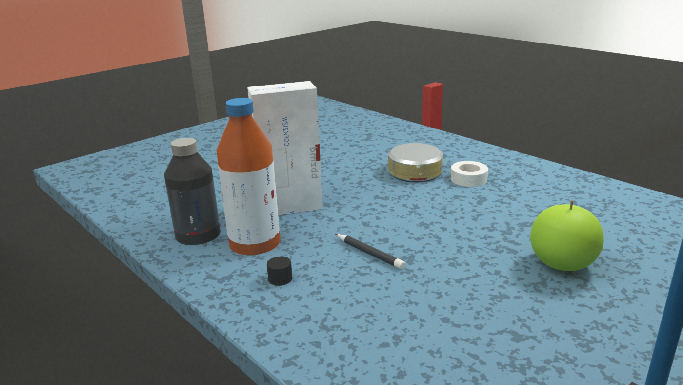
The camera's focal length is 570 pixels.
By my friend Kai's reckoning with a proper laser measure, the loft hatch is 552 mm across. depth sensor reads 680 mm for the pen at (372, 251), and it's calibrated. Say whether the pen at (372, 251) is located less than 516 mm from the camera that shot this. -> No.
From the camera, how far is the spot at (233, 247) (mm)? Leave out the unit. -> 702
